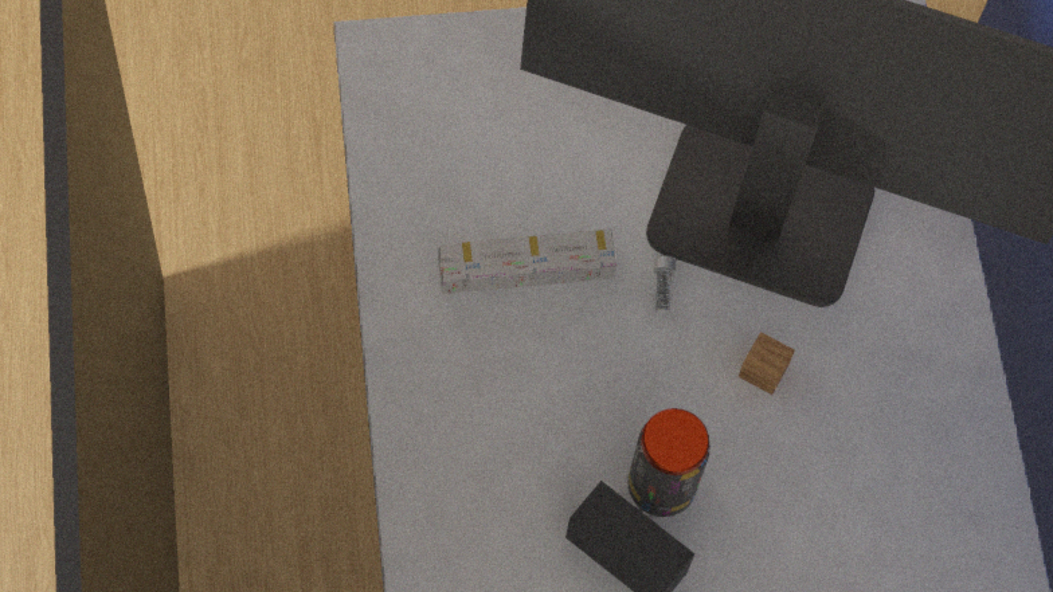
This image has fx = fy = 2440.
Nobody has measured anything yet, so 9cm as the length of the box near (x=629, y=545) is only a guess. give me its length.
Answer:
12cm
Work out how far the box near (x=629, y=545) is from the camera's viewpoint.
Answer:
241cm
